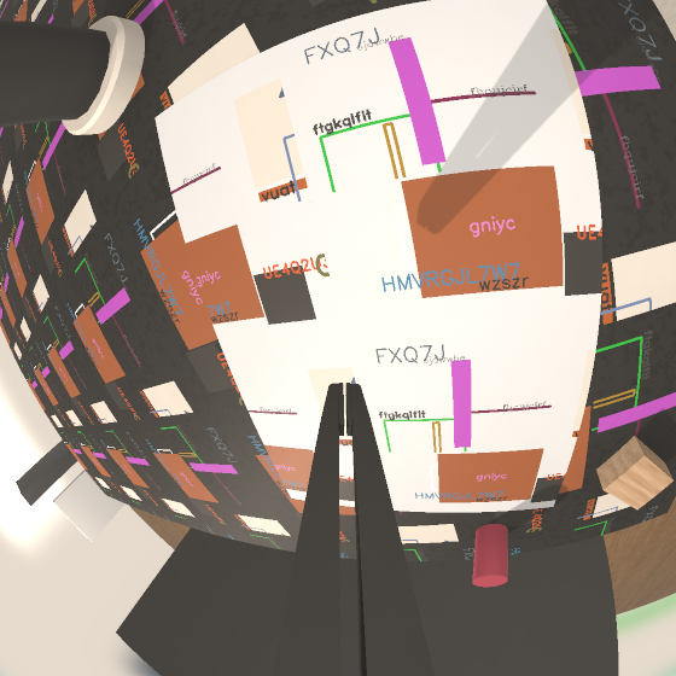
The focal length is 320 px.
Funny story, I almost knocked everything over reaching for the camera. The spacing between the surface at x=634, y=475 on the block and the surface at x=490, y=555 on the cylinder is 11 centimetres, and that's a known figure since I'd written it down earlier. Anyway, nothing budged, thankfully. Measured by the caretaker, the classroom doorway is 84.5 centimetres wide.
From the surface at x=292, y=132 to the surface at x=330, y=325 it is 9.3 centimetres.
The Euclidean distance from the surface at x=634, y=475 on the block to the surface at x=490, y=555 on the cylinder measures 11 centimetres.
